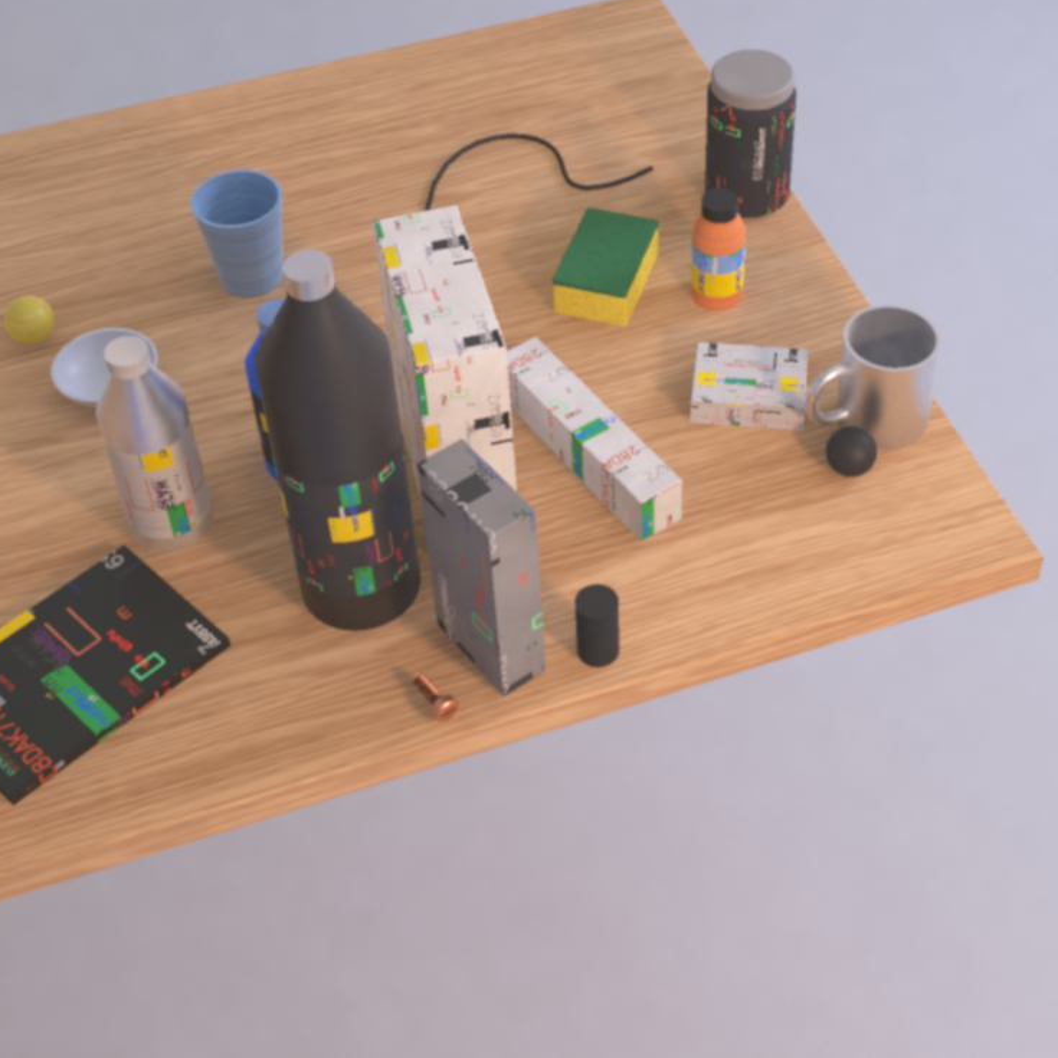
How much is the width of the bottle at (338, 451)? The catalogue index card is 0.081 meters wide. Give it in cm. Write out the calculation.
Depth ≈ 126.0 cm
Opposite edges: (272, 453), (399, 427)
Apparent span = √((399 - 272)² + (453 - 427)²) = 130 px
Focal length ≈ 1910 px
True span = depth × apparent span / focal length = 126.0 × 130 / 1910 = 8.6 cm
